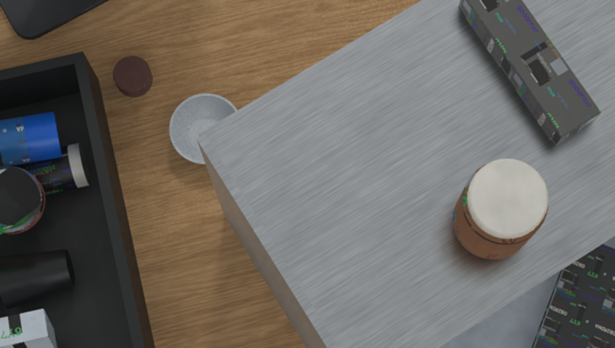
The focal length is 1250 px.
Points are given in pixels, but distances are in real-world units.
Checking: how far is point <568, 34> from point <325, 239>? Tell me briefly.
A string stretched from point <568, 34> to point <325, 239> would measure 0.336m.
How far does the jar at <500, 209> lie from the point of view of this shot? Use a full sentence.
The distance from the camera to the jar at <500, 209> is 1.147m.
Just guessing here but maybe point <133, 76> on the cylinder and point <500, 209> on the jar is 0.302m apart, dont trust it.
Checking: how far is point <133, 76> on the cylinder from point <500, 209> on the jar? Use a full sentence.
The segment joining point <133, 76> on the cylinder and point <500, 209> on the jar has a length of 0.705m.
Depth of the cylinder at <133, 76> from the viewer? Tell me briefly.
The camera is separated from the cylinder at <133, 76> by 1.694m.
